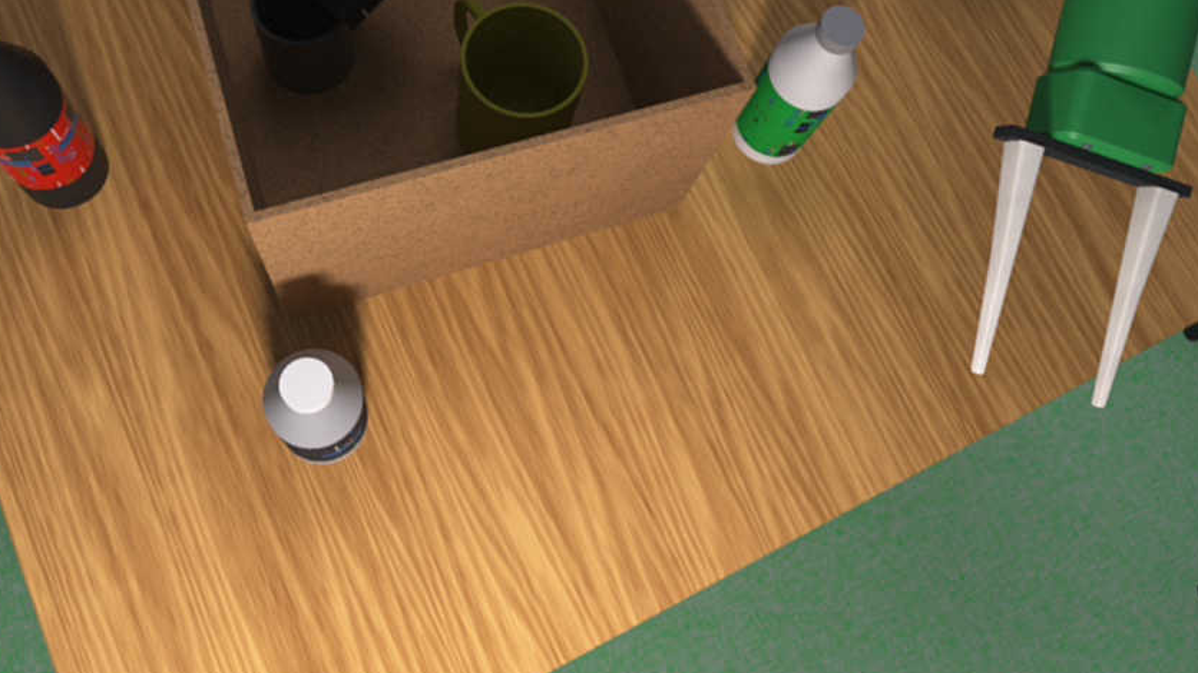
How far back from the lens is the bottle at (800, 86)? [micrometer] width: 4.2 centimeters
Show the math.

True span = 4.2 cm (your figure)
Opposite edges: (769, 57), (831, 108)
Span in the image = sqrt((831 - 769)^2 + (108 - 57)^2) = 80 px
Focal length ≈ 1150 px
Depth = focal length * true span / span in the image = 1150 * 4.2 / 80 = 60.4 cm
